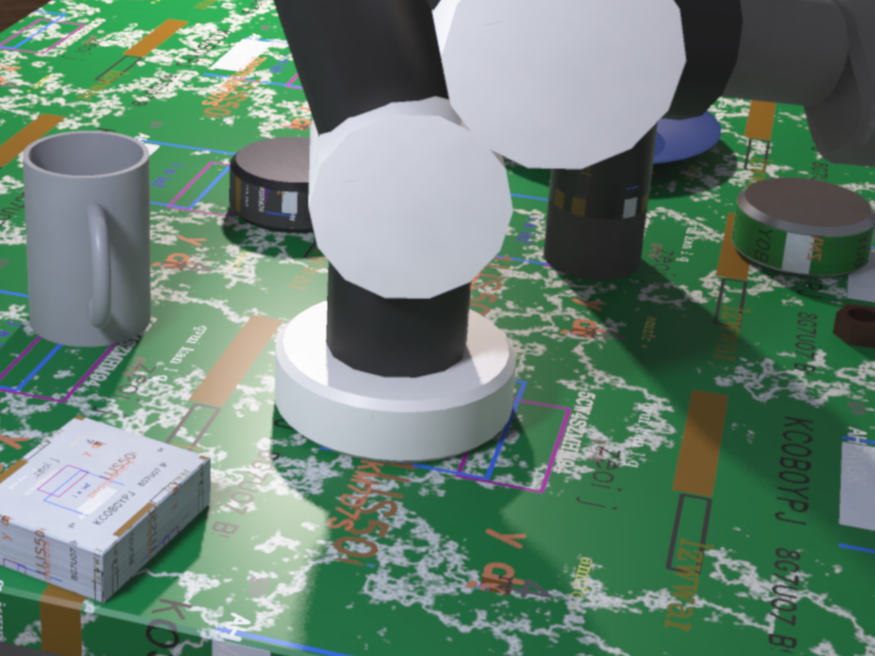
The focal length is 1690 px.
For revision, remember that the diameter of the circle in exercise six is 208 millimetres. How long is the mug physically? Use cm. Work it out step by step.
Distance from the camera: about 92.5 cm
Endpoints: (85, 131), (88, 346)
Size in the image = sqrt((88 - 85)^2 + (346 - 131)^2) = 215 px
Physical size = distance from the camera * size in the image / focal length = 92.5 * 215 / 1690 = 11.8 cm
